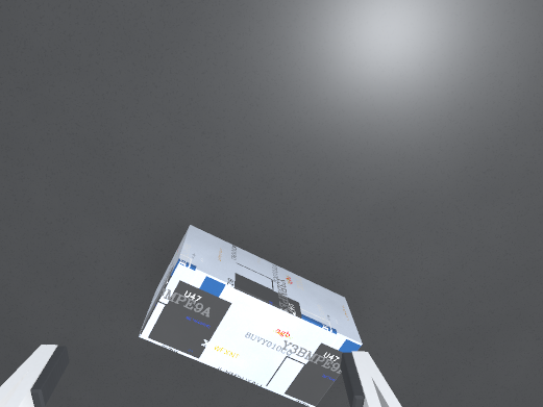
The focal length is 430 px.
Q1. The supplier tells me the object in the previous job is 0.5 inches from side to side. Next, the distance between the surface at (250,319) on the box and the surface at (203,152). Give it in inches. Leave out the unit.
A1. 3.8

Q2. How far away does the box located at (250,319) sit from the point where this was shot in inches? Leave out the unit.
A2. 8.9

